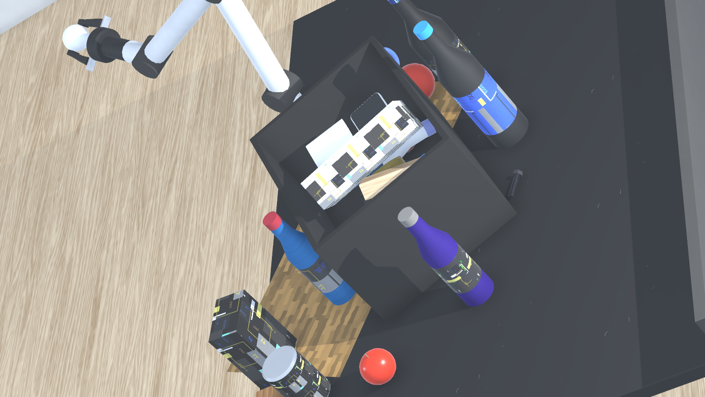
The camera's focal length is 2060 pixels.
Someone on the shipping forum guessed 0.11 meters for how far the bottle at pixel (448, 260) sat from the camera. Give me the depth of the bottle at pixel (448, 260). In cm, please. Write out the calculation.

True size ~ 5.9 cm
Edge pixels: (431, 267), (457, 242)
Apparent size = sqrt((457 - 431)**2 + (267 - 242)**2) = 36 px
Distance from the camera = focal length * true size / apparent size = 2060 * 5.9 / 36 = 337.6 cm
